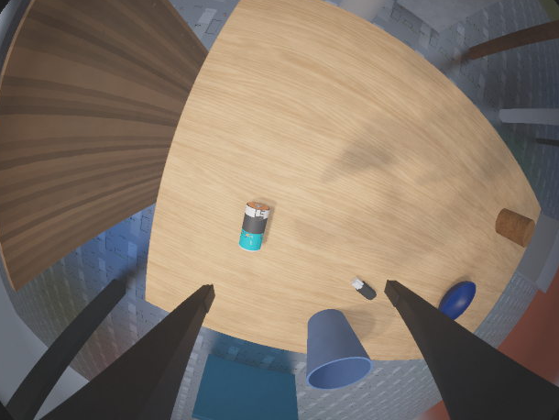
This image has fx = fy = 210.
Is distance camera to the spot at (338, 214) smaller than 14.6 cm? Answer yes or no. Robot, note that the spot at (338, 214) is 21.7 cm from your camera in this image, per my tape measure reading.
No.

